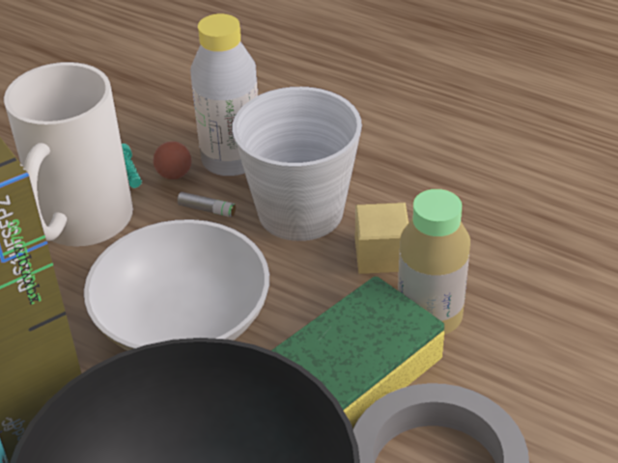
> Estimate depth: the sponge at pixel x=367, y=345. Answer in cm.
Around 68.1 cm.
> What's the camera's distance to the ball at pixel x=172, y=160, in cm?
Around 83.6 cm.
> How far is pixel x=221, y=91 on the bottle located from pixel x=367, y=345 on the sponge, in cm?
Around 23.6 cm.
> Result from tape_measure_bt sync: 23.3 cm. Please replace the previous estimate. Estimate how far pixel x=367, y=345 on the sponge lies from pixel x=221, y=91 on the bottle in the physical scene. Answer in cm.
23.3 cm.
